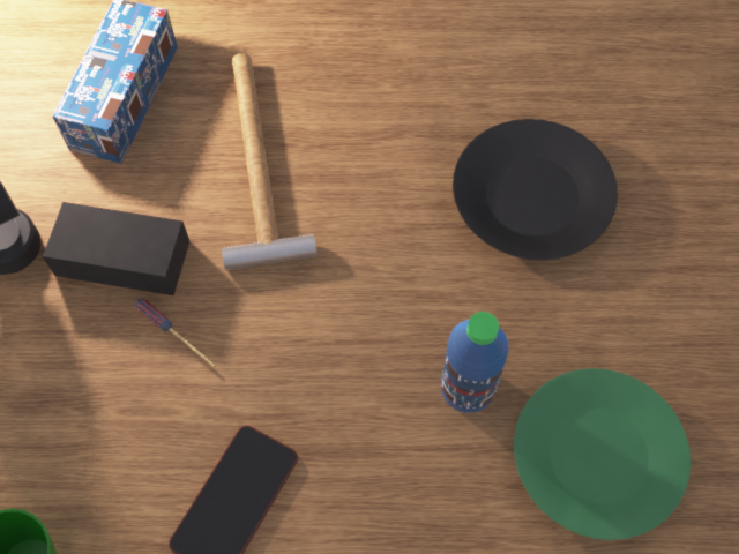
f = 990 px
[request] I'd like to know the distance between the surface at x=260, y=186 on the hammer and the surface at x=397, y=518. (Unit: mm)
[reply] 430 mm
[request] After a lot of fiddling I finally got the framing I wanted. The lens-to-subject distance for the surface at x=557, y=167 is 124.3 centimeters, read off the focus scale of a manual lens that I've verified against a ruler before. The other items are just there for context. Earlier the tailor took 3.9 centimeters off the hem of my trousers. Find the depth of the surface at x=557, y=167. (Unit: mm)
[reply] 1243 mm
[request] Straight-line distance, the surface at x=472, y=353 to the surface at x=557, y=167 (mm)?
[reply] 360 mm
